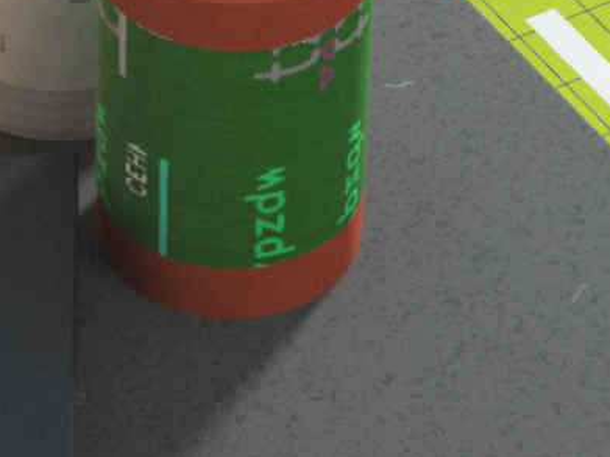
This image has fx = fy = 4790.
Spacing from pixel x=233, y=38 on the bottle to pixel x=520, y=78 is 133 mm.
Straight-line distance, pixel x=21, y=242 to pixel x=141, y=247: 31 mm.
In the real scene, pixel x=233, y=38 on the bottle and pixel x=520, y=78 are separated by 133 mm, point to point.
